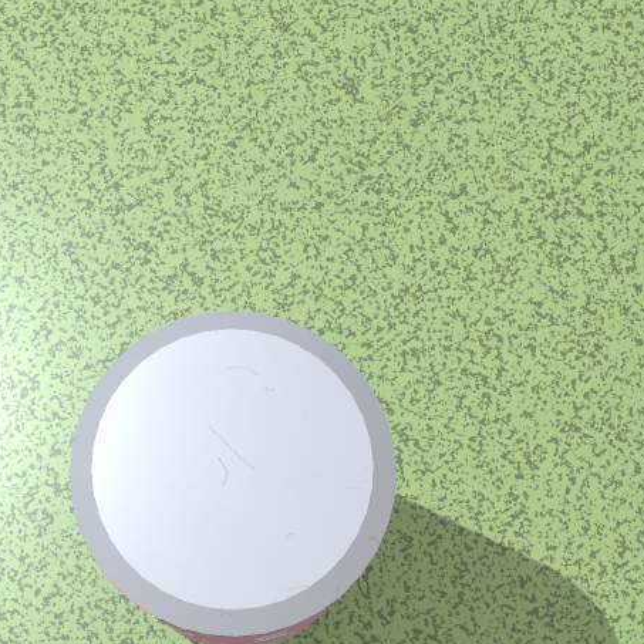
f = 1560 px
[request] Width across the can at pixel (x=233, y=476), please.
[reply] 5.2 cm
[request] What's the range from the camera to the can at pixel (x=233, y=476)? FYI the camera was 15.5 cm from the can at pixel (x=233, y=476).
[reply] 15.5 cm
